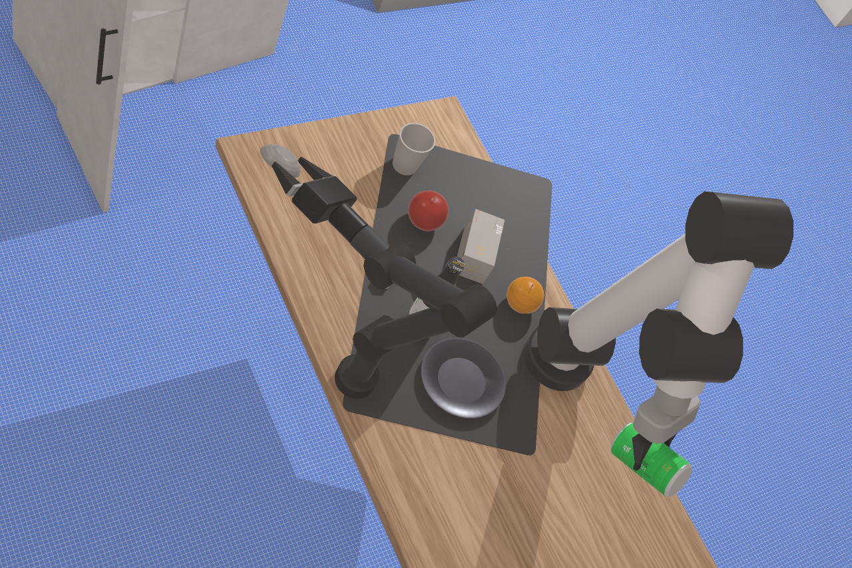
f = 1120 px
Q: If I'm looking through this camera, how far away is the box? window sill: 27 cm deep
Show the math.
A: Physical size ~ 13.7 cm
Endpoints: (471, 279), (487, 213)
Size in pixels = sqrt((487 - 471)**2 + (279 - 213)**2) = 68 px
Distance = focal length * physical size / size in pixels = 1120 * 13.7 / 68 = 225.6 cm
